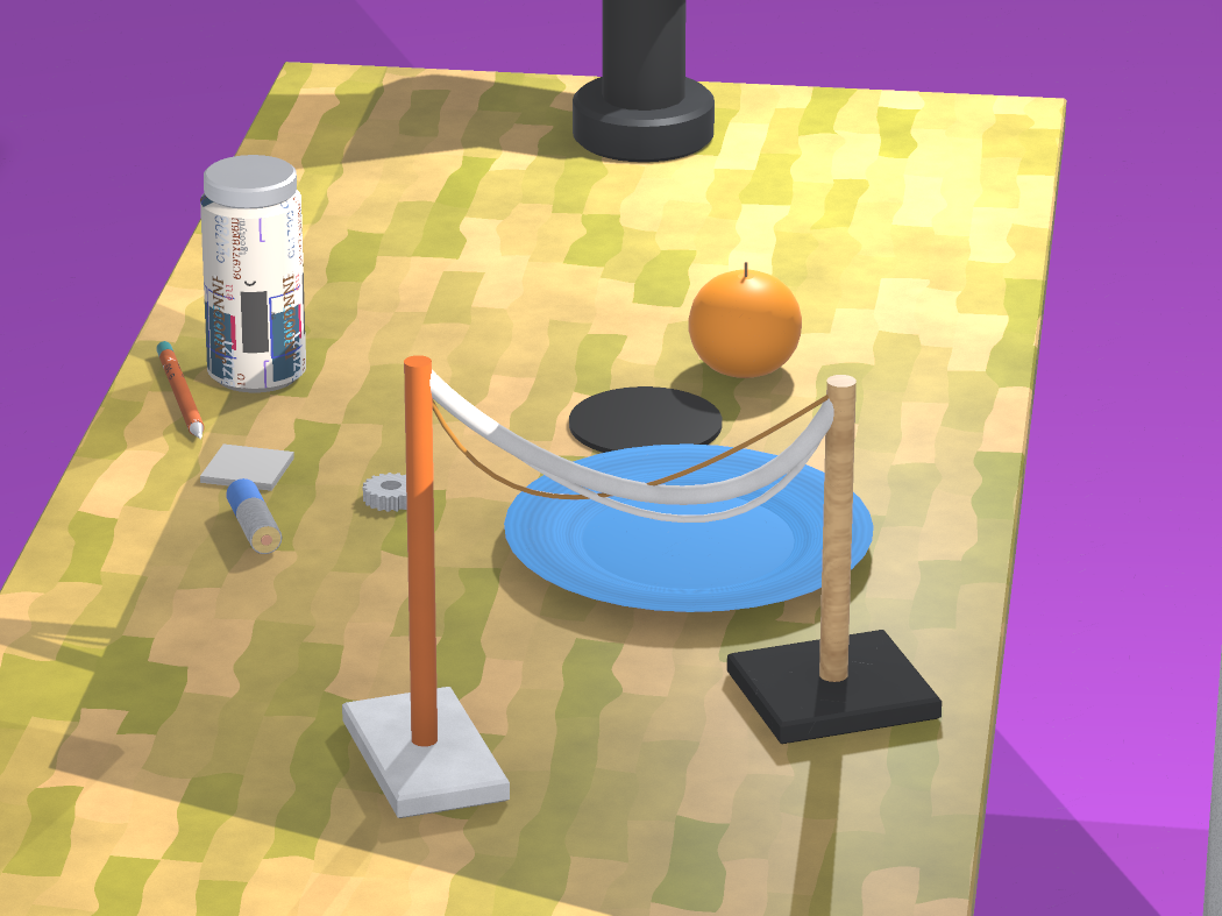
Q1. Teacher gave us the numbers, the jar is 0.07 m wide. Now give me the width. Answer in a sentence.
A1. For the jar, the width is 0.07 m.

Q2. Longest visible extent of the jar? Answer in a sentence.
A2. The longest visible dimension of the jar is 0.17 m.

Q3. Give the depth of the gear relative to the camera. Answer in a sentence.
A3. The camera sees the gear at a depth of 3.1 m.

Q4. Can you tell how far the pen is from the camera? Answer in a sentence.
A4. In camera coordinates, the pen has a depth of 3.25 m.

